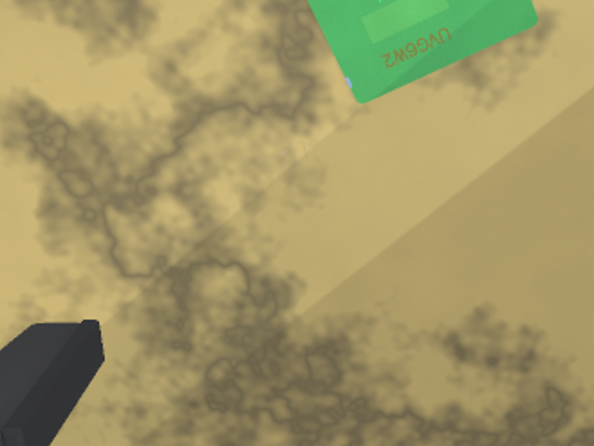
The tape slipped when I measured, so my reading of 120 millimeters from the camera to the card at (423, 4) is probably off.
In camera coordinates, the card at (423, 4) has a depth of 371 millimeters.
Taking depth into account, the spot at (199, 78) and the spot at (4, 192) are 110 millimeters apart.
